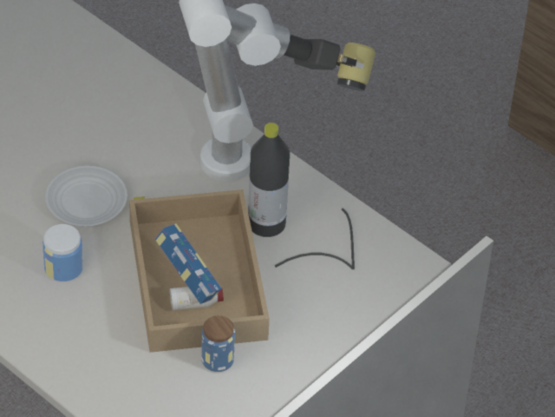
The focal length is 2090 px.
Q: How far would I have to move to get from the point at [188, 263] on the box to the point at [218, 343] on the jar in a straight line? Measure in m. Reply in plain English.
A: Between the point at [188, 263] on the box and the point at [218, 343] on the jar, the distance is 0.22 m.
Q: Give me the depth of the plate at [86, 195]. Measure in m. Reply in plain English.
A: Relative to the camera, the plate at [86, 195] sits at a depth of 4.82 m.
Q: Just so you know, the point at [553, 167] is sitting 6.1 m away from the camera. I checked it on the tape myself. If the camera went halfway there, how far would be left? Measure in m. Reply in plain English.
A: It works out to 3.05 m.
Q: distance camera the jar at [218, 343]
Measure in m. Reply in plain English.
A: The jar at [218, 343] sits 4.39 m from the camera.
